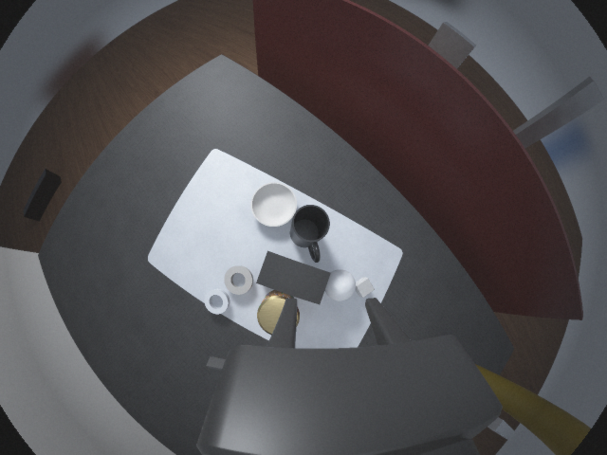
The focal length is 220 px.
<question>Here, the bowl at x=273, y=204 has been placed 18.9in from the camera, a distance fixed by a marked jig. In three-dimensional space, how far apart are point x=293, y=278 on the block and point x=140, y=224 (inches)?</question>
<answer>16.1</answer>
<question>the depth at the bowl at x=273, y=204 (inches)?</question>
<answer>18.9</answer>
